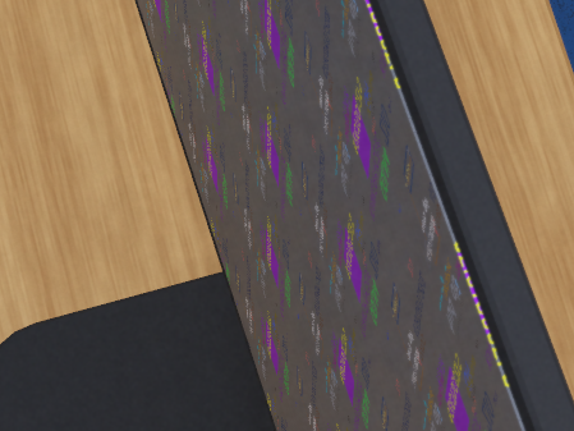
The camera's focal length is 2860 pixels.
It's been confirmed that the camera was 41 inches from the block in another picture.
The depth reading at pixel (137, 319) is 40.5 inches.
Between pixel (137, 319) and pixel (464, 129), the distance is 21 inches.
